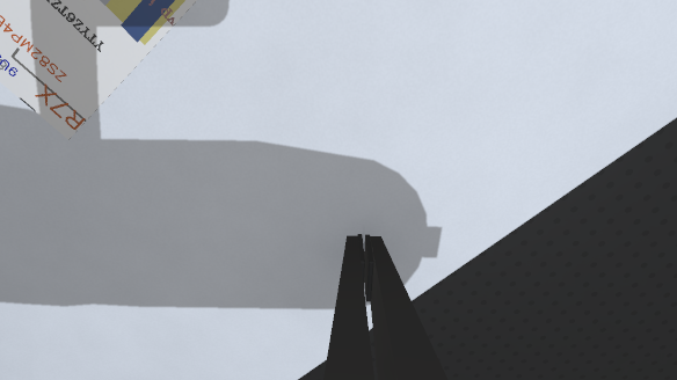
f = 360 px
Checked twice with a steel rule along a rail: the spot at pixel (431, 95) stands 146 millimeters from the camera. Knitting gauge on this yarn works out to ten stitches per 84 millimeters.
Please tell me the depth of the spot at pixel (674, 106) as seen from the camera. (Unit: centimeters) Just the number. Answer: 15
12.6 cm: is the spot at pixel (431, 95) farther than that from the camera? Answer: yep
